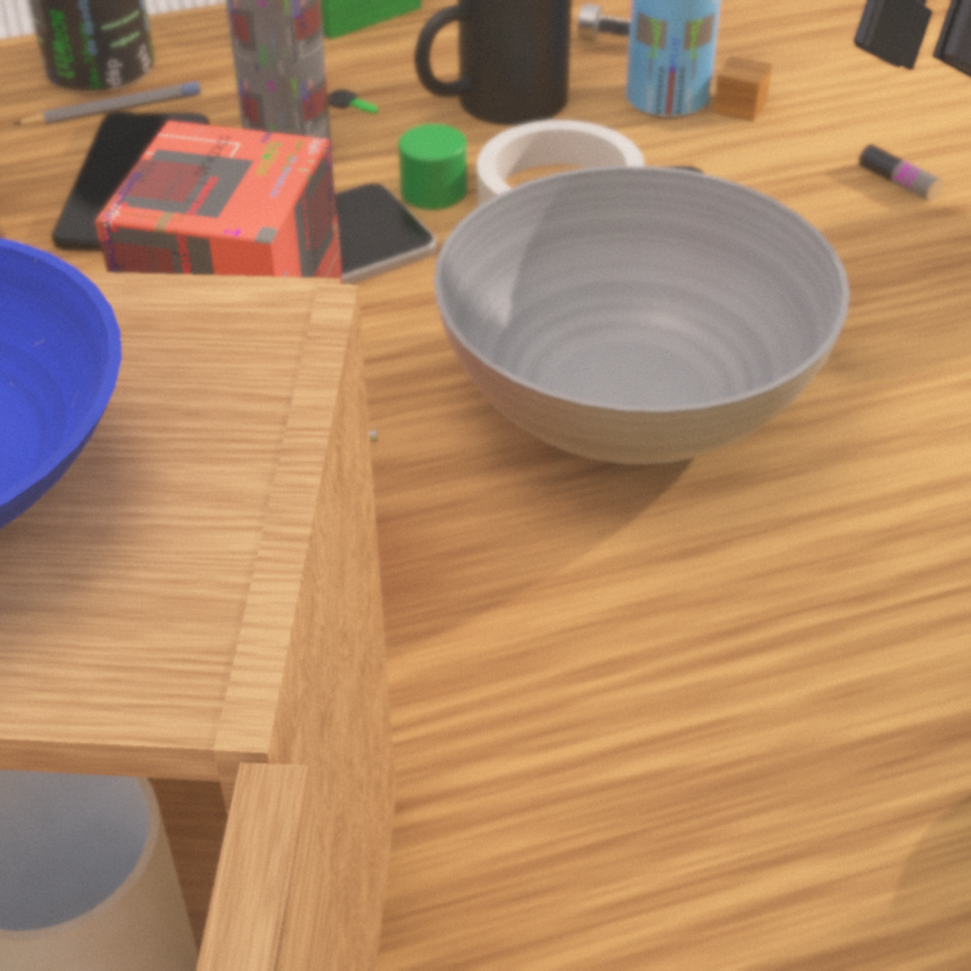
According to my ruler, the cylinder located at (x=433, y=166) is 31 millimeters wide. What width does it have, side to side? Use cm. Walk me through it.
Real span ≈ 3.1 cm (from the question)
So the width is 3.1 cm.
